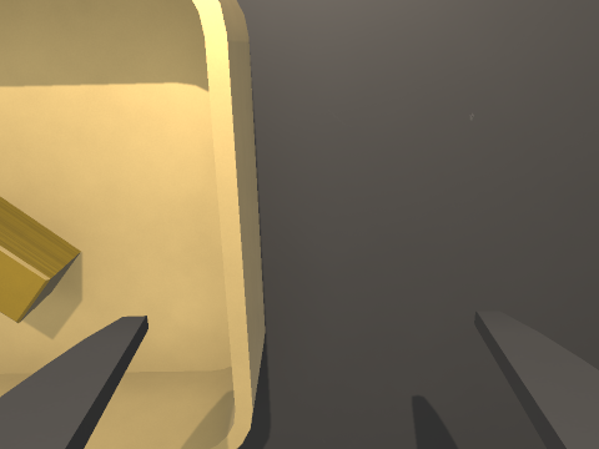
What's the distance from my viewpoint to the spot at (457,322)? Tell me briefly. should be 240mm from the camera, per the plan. 297mm, roughly.
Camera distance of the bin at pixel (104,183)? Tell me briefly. The camera is 270mm from the bin at pixel (104,183).
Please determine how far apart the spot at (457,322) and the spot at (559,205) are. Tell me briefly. Roughly 86mm in a straight line.
